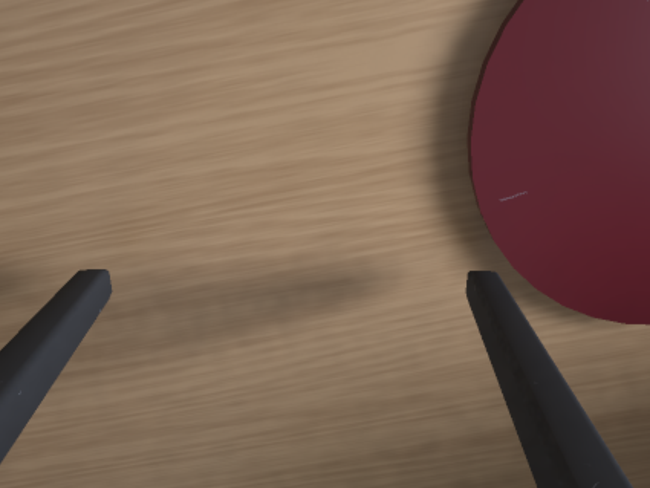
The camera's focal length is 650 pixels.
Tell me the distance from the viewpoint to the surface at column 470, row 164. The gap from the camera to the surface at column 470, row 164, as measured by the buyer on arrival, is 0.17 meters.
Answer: 0.17 meters
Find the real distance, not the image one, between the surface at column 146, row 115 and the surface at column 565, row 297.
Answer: 0.12 meters
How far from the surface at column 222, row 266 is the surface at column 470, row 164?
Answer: 0.07 meters
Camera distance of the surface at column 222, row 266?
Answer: 0.19 meters
